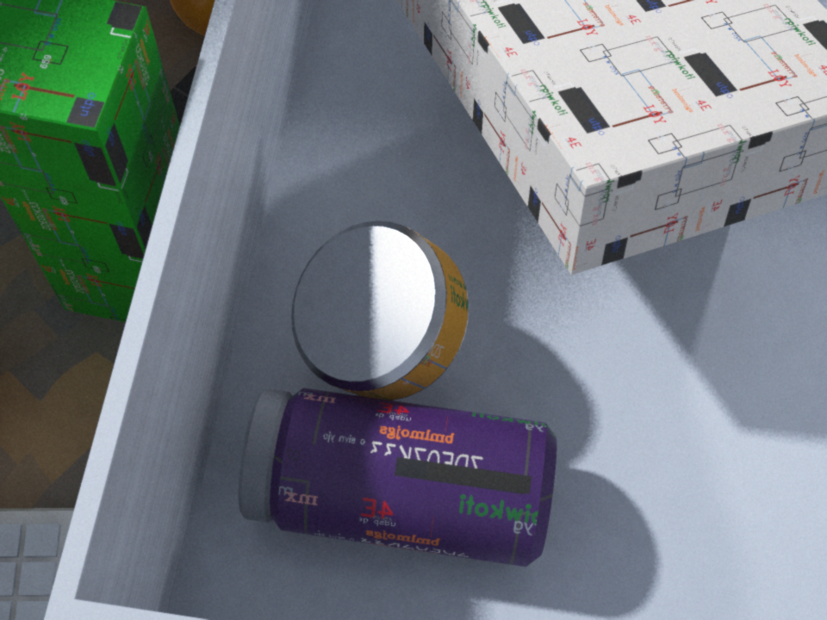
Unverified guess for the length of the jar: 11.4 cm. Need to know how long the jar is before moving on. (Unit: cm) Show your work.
Distance ≈ 56.3 cm
Endpoints: (242, 452), (551, 496)
Apparent size = √((551 - 242)² + (496 - 452)²) = 312 px
Focal length ≈ 1220 px
True size = distance × apparent size / focal length = 56.3 × 312 / 1220 = 14.4 cm
